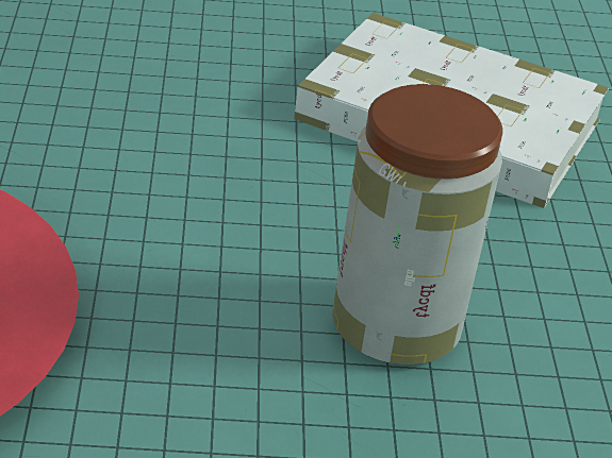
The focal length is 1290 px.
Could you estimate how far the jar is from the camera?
668 millimetres

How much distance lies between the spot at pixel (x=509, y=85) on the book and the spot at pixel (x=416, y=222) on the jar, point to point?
301 millimetres

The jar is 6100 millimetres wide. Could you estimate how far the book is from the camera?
932 millimetres

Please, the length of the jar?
158 millimetres

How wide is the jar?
That 6100 millimetres doesn't fit this picture. I'd estimate 74 millimetres.

